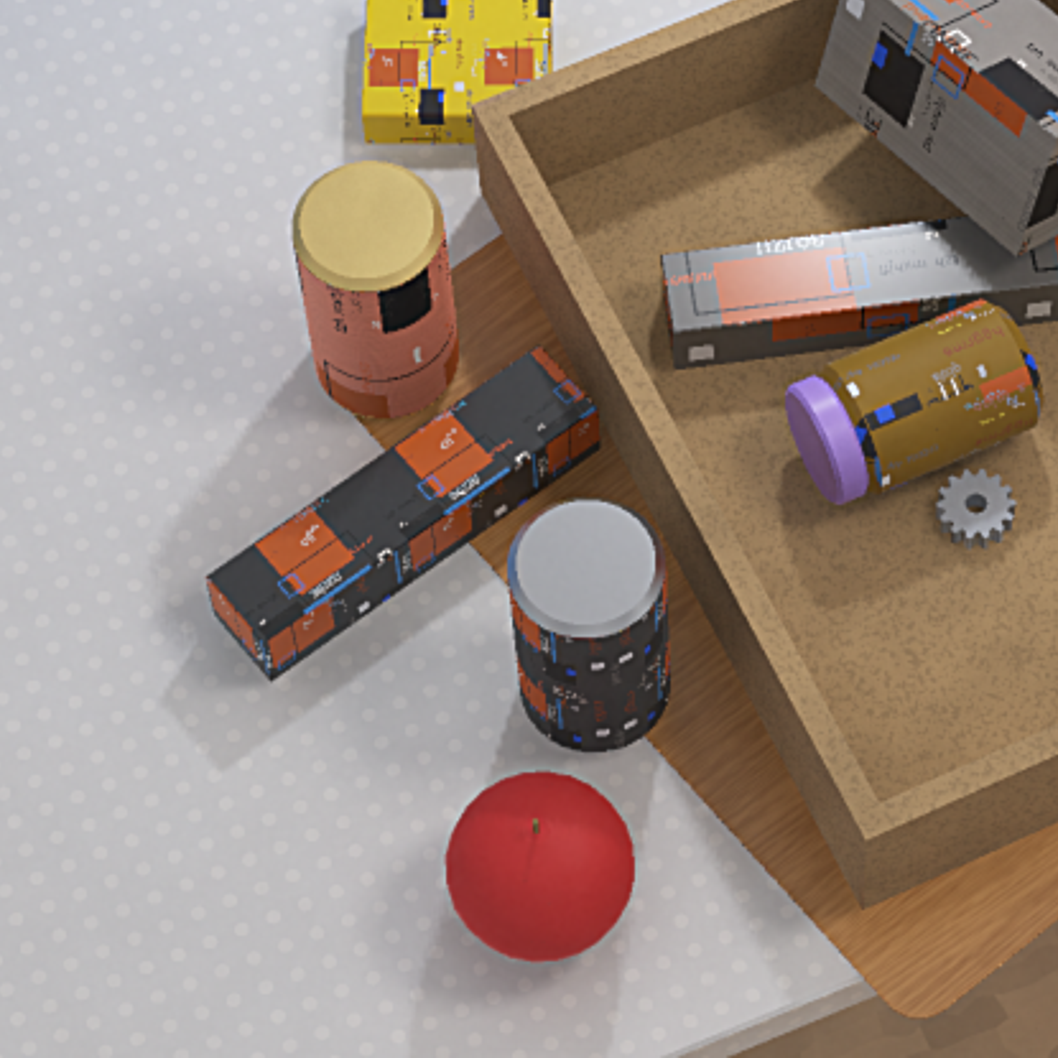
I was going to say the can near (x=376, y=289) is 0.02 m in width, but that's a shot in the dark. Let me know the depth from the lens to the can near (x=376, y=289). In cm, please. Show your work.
Actual size: about 6.3 cm
Edges: (305, 301), (448, 278)
Size in the image = sqrt((448 - 305)^2 + (301 - 278)^2) = 145 px
Focal length: about 4560 px
Depth = focal length * actual size / size in the image = 4560 * 6.3 / 145 = 198.1 cm
